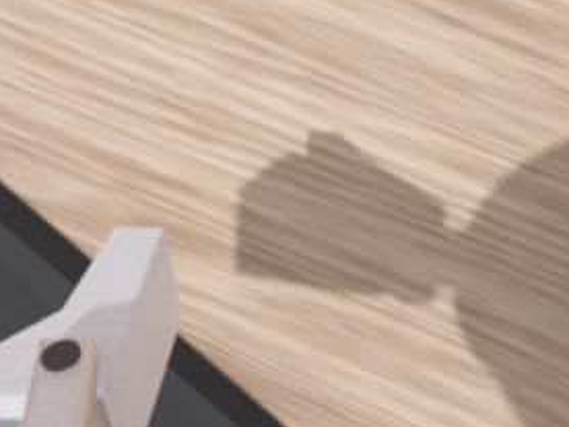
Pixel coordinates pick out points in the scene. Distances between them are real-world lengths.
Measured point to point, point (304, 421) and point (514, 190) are 8 centimetres apart.
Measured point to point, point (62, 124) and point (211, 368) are 6 centimetres apart.
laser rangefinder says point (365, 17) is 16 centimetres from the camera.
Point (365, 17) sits 16 centimetres from the camera.
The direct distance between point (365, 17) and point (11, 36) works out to 8 centimetres.
